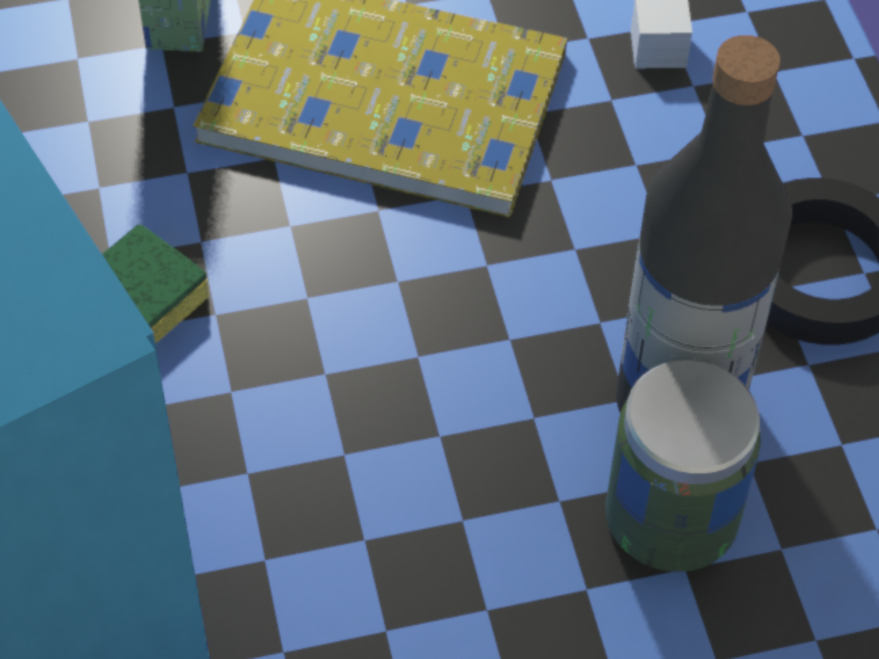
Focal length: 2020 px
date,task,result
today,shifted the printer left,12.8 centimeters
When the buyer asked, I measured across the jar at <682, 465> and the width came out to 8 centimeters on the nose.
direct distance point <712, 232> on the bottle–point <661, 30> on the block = 37.2 centimeters
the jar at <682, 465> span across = 8 centimeters
